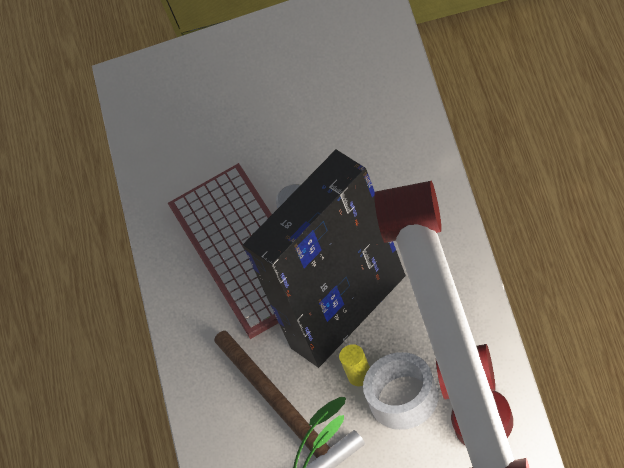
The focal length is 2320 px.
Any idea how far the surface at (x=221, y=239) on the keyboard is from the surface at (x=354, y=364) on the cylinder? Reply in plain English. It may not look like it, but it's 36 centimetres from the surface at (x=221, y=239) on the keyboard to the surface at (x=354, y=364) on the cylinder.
It comes to 36 centimetres.
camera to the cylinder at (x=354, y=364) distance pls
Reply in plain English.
337 centimetres.
